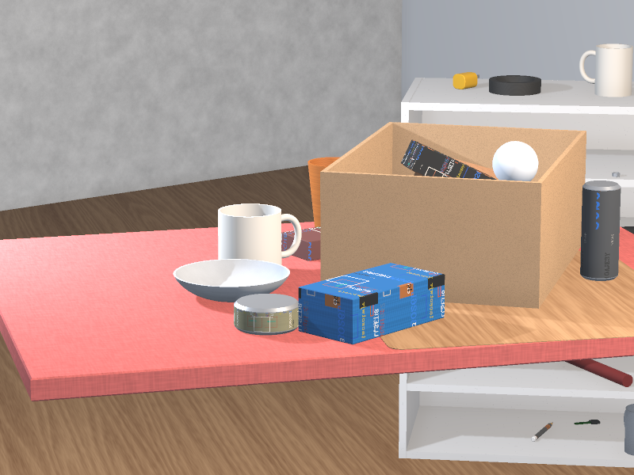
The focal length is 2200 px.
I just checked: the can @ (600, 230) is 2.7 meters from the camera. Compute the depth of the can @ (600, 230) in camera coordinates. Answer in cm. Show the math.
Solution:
Depth ≈ 270.0 cm (given)
Answer: 270.0 cm
